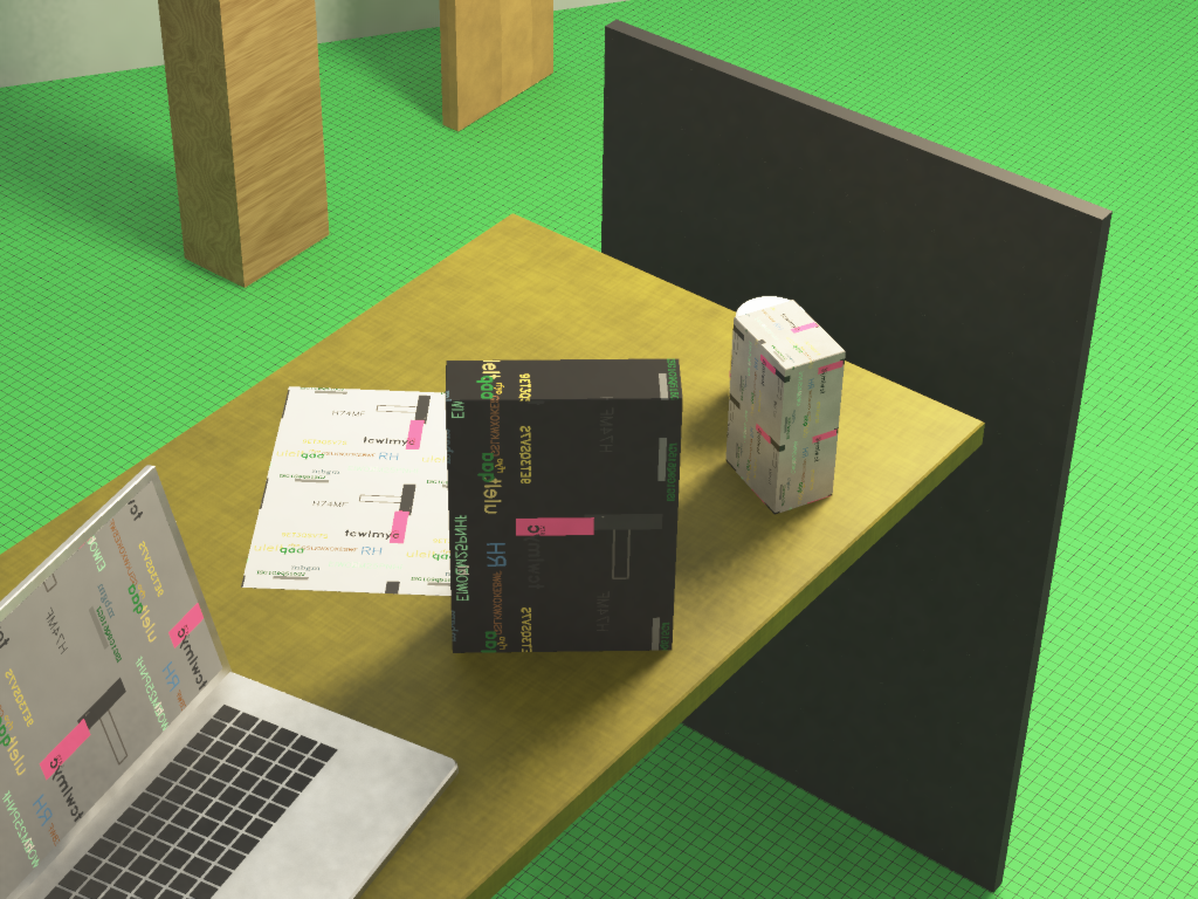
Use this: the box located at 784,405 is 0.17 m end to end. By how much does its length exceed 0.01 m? 0.16 m
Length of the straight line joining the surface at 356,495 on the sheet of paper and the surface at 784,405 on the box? 0.36 m
